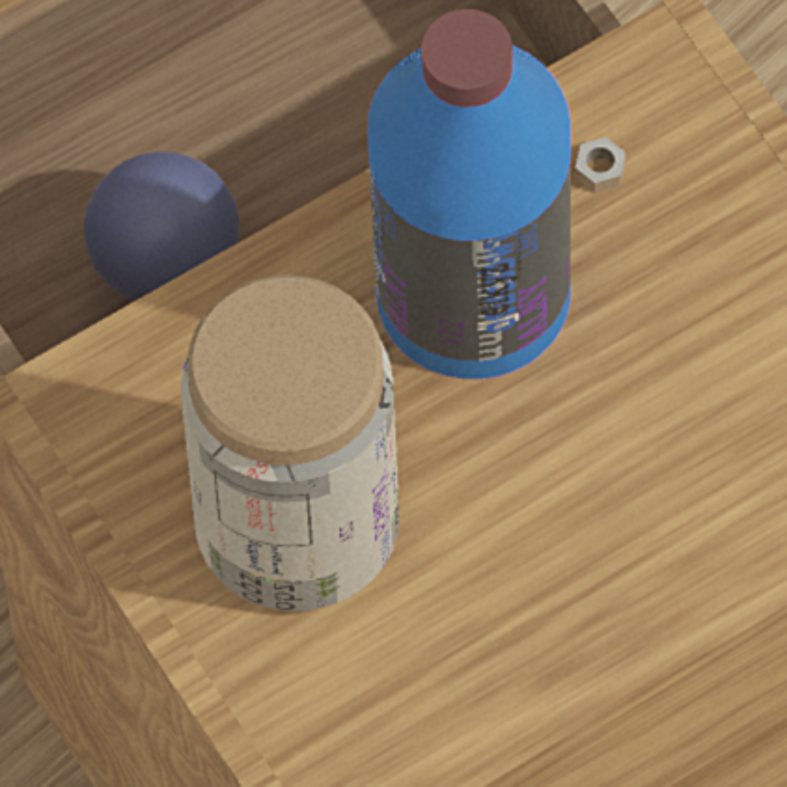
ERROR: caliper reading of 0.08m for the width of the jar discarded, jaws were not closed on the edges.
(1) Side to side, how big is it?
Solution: 0.07m
